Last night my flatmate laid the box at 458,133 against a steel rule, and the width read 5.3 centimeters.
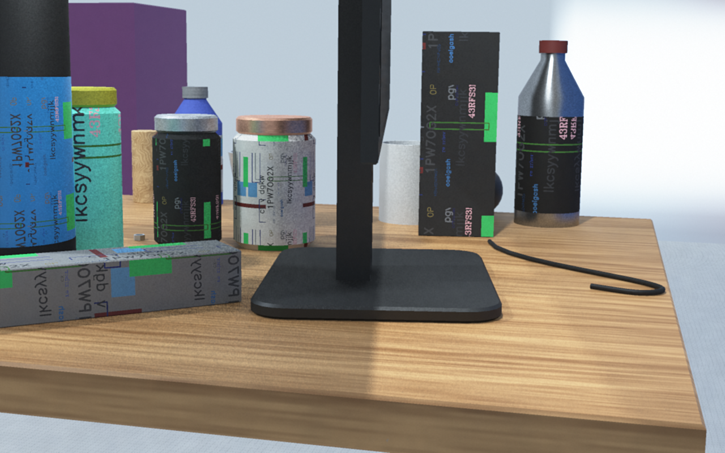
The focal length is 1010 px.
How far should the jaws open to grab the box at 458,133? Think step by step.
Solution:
Actual size = 5.3 cm (from the question)
No estimate is needed, so the answer is 5.3 cm.
